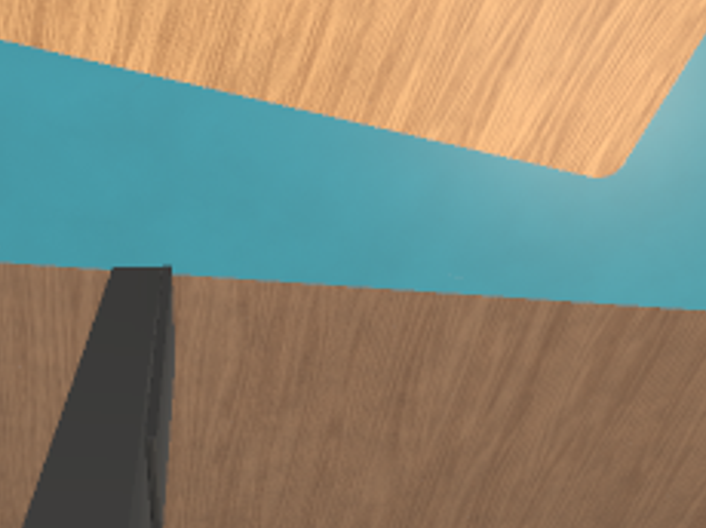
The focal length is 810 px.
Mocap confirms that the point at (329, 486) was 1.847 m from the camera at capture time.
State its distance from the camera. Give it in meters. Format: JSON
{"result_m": 1.847}
